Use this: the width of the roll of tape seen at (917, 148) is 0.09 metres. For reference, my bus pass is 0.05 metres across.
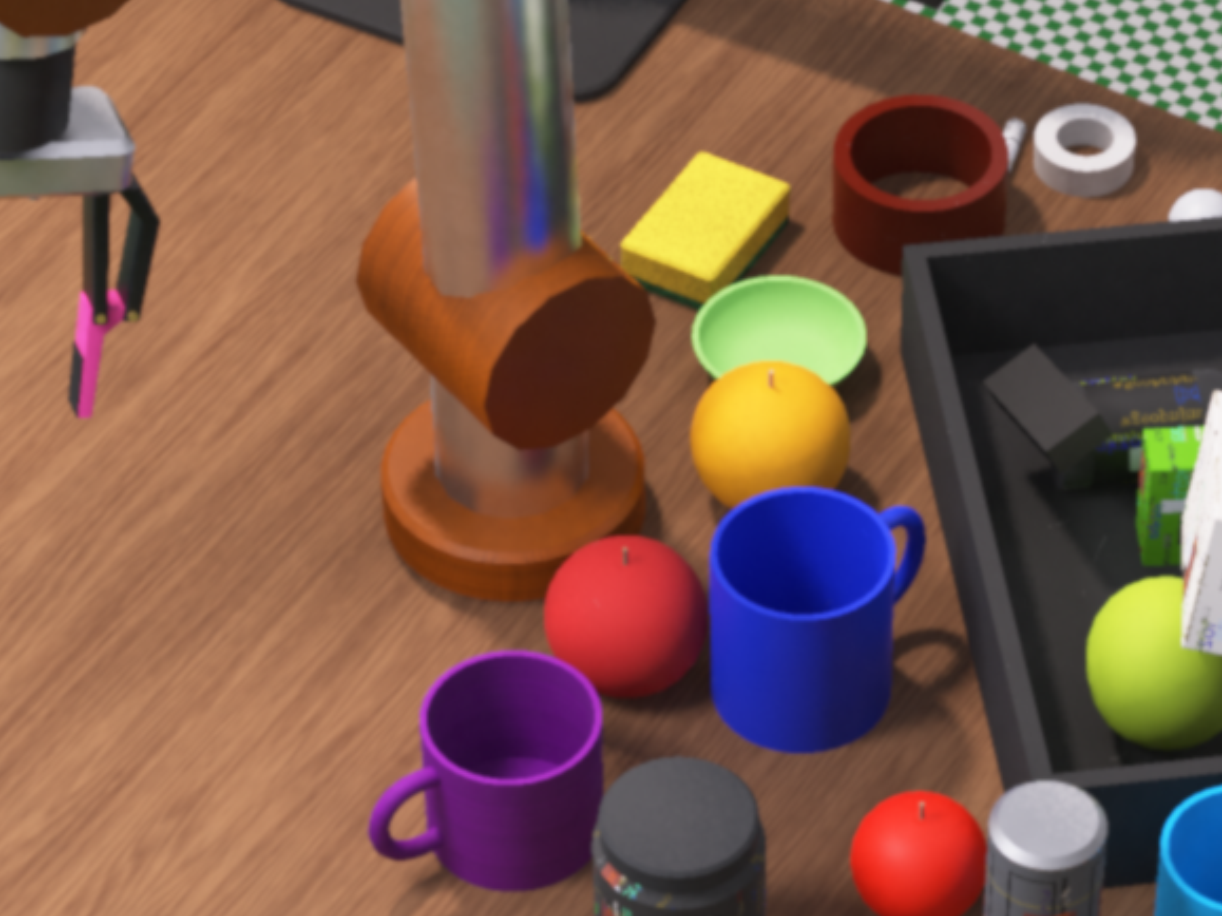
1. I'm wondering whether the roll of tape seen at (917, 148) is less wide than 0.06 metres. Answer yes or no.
No.
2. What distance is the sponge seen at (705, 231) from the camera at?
2.74 metres.
